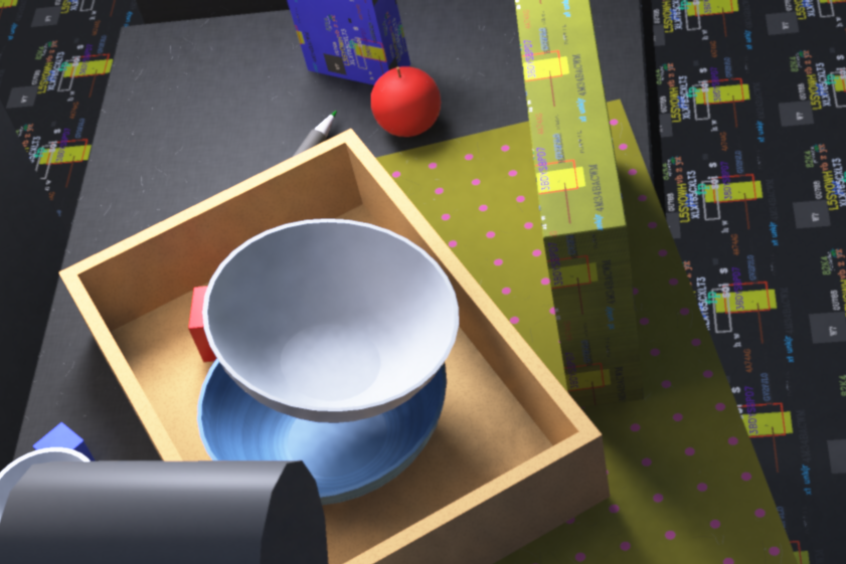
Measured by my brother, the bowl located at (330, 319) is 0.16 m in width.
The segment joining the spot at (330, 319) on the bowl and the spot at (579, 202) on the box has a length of 0.213 m.
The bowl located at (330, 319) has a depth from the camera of 1.043 m.
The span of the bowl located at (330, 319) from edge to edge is 0.16 m.
